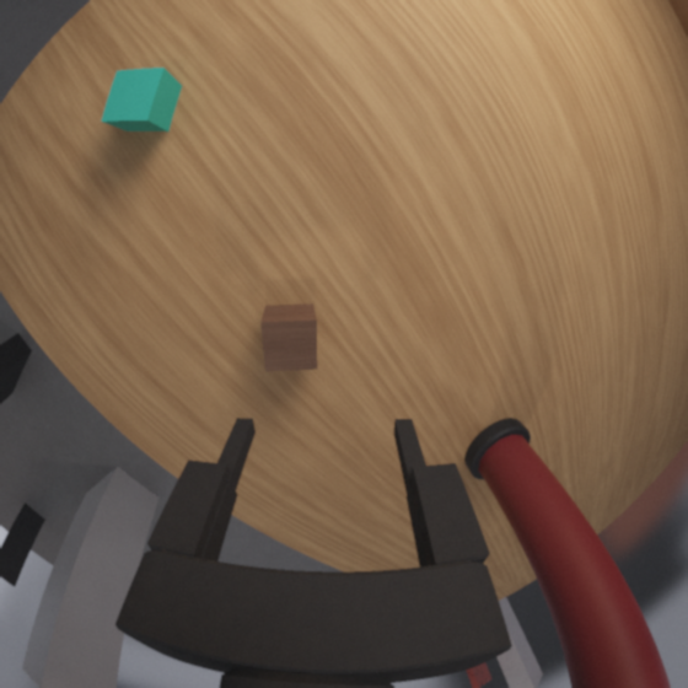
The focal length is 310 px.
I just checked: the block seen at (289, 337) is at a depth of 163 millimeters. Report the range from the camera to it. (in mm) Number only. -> 163
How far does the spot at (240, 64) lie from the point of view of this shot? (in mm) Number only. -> 119
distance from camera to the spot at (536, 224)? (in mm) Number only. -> 185
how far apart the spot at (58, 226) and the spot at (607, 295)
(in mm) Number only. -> 454
